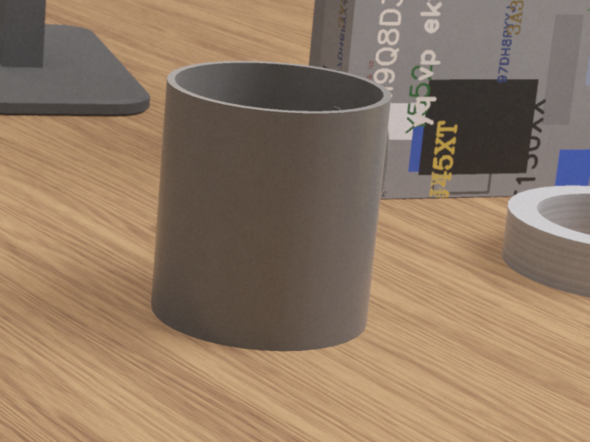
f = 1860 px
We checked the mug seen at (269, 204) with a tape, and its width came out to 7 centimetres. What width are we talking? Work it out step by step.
Physical span ≈ 7.0 cm (as stated)
Answer: 7.0 cm
